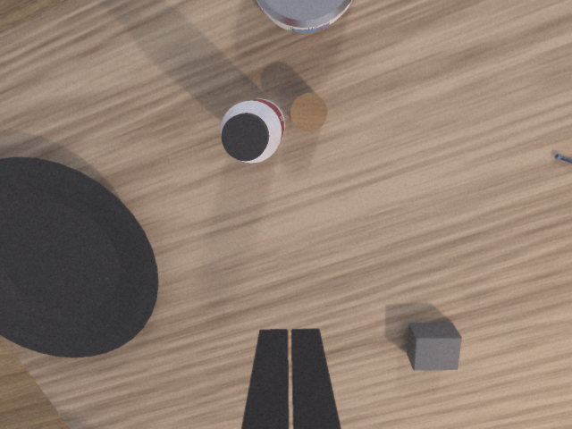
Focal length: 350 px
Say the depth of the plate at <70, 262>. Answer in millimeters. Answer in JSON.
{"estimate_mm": 368}
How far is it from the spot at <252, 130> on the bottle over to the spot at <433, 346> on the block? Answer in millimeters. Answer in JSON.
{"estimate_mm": 285}
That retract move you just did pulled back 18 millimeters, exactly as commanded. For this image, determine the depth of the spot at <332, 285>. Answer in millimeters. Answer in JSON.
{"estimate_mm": 368}
